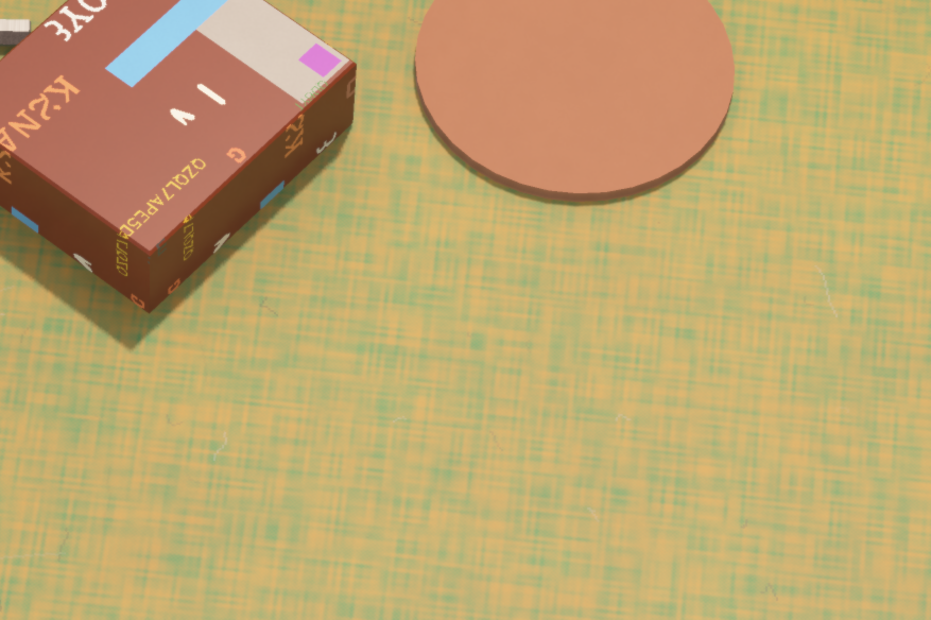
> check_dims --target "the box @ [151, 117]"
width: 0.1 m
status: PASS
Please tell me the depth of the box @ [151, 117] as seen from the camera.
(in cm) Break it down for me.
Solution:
Physical size ≈ 10.0 cm (from the question)
Opposite edges: (30, 226), (269, 3)
Size in pixels = √((269 - 30)² + (226 - 3)²) = 327 px
Focal length ≈ 5460 px
Depth = focal length · physical size / size in pixels = 5460 · 10.0 / 327 = 167.0 cm
